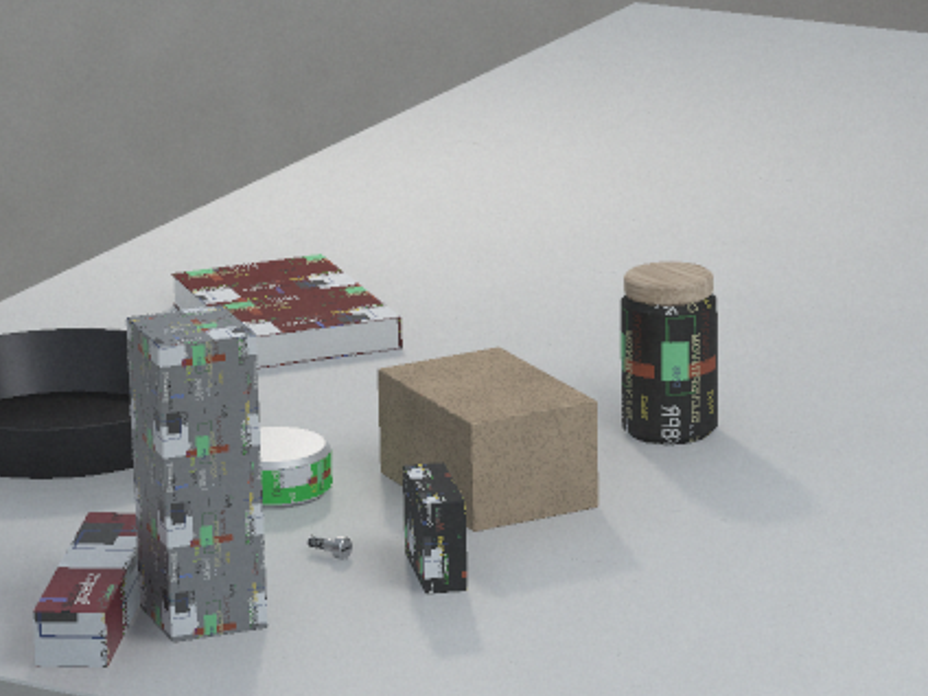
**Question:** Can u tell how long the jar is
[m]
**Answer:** 0.13 metres.

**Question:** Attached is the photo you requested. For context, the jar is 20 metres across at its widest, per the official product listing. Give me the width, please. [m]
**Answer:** 20 metres can't be right. It looks like about 0.07 metres.

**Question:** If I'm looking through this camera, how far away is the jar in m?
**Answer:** 3.42 metres.

